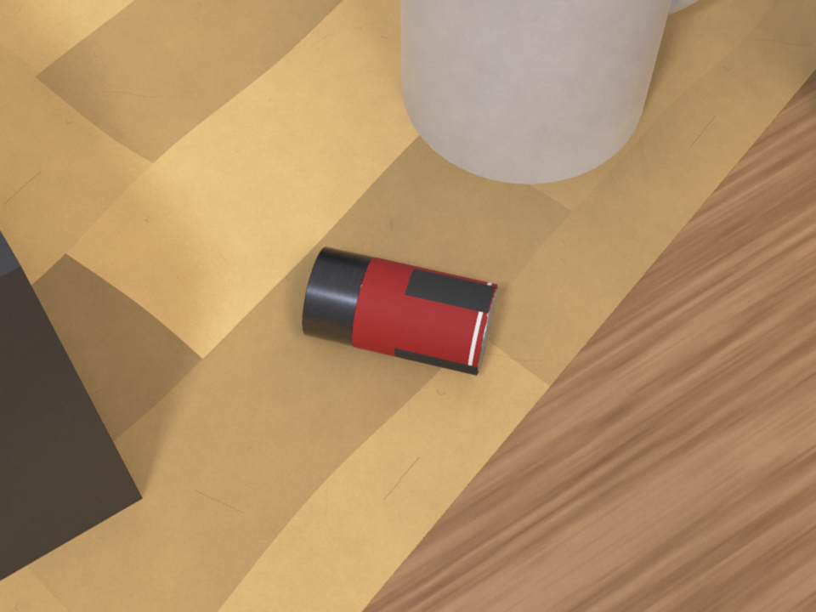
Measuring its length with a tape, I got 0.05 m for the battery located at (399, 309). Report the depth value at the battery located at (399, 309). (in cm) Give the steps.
True span ≈ 5.0 cm (given)
Endpoints: (307, 288), (489, 330)
Span in the image = √((489 - 307)² + (330 - 288)²) = 187 px
Focal length ≈ 1240 px
Distance from the camera = focal length × true span / span in the image = 1240 × 5.0 / 187 = 33.2 cm
